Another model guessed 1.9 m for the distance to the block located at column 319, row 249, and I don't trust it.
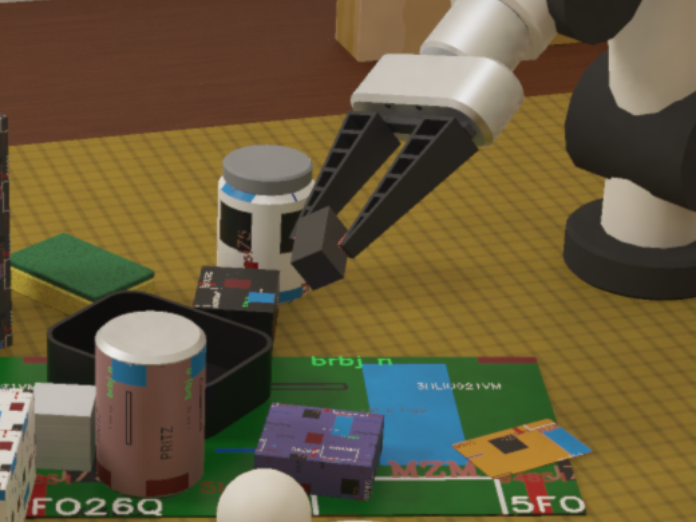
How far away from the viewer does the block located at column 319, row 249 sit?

Around 1.68 m

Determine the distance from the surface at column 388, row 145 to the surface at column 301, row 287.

Around 0.2 m

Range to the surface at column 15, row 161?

Around 2.18 m

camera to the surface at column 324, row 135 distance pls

Around 2.26 m

